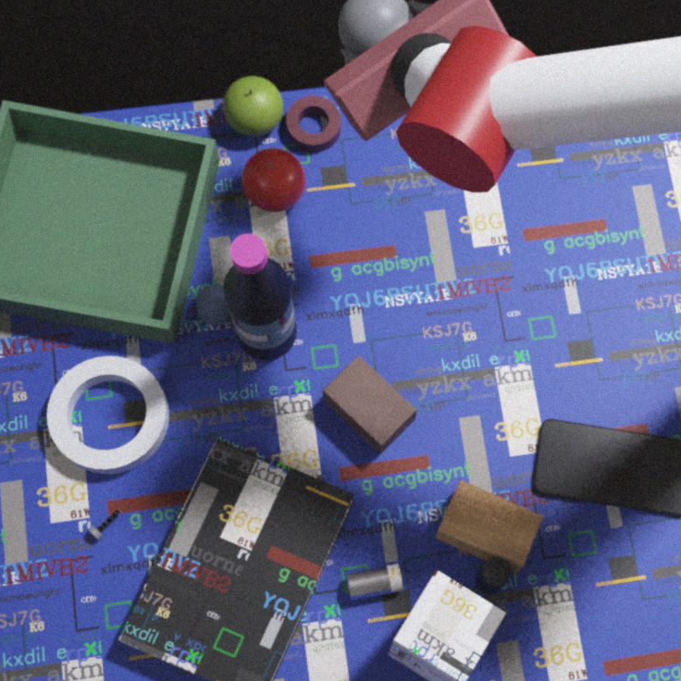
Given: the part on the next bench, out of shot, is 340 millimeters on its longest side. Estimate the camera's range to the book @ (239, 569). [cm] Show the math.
Physical size ≈ 20.8 cm
Endpoints: (191, 672), (283, 465)
Size in the image = sqrt((283 - 191)^2 + (672 - 465)^2) = 227 px
Focal length ≈ 1300 px
Depth = focal length * physical size / size in the image = 1300 * 20.8 / 227 = 119.1 cm
